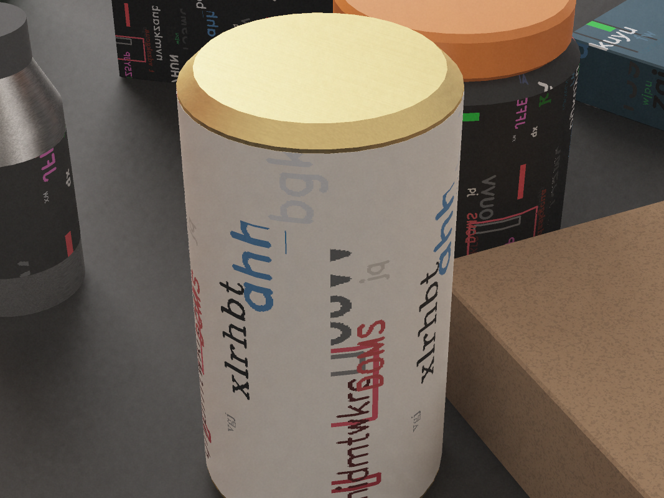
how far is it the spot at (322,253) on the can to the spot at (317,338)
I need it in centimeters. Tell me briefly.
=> Somewhere around 2.4 centimeters.
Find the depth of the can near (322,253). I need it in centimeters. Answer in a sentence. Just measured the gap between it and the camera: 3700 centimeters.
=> I think there's been a mix-up: it looks like 27.6 centimeters, not 3700 centimeters.
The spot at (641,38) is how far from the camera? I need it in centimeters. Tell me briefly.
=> 52.4 centimeters, roughly.
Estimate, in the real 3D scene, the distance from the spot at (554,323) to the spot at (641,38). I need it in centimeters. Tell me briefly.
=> Estimated: 22.4 centimeters.
